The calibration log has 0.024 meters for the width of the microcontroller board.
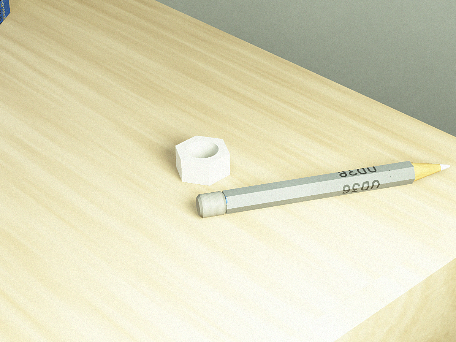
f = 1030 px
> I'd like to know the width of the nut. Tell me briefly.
I'd put it at 0.021 meters.
